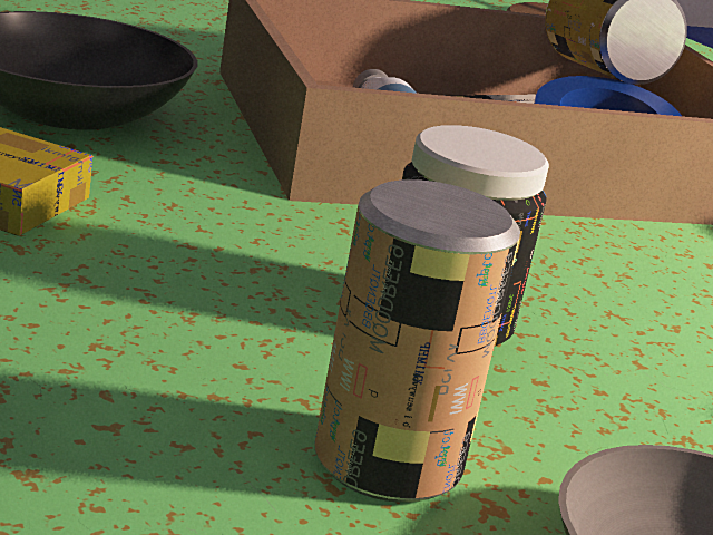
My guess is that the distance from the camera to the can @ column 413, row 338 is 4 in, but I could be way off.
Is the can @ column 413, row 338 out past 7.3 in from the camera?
Yes
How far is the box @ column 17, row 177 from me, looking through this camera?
Around 28.5 in
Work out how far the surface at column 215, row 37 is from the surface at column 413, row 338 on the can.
Around 27.3 in
